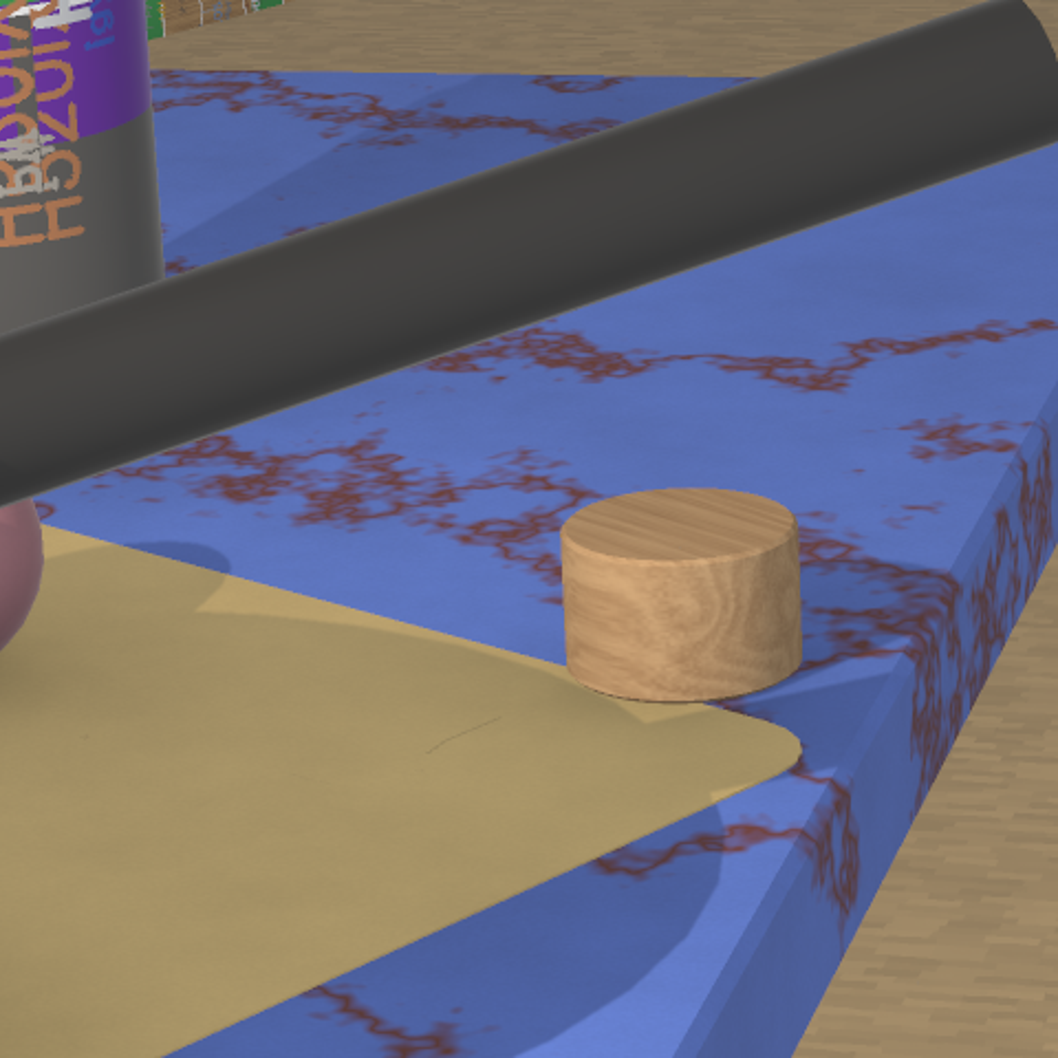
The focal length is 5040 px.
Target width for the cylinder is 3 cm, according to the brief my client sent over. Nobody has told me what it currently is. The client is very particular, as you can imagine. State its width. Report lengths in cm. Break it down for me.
Distance ~ 80.2 cm
Edges: (564, 599), (798, 591)
Size in pixels = sqrt((798 - 564)**2 + (599 - 591)**2) = 234 px
True size = distance * size in pixels / focal length = 80.2 * 234 / 5040 = 3.7 cm
